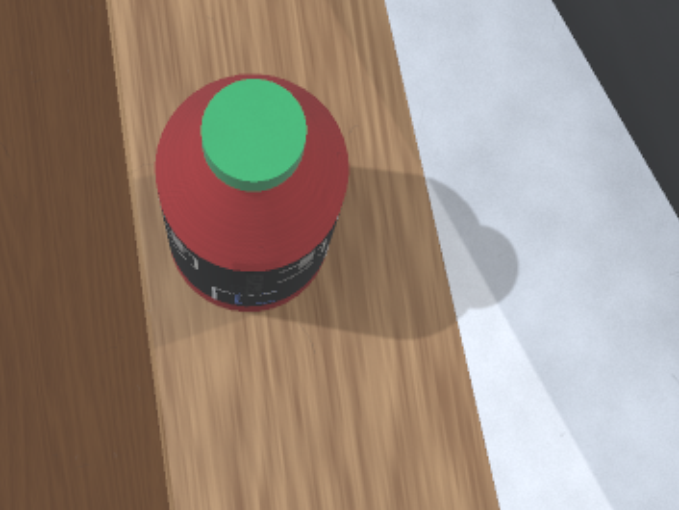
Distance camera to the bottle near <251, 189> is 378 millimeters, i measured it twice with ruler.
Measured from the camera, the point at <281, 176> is 373 millimeters away.
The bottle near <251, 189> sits 378 millimeters from the camera.
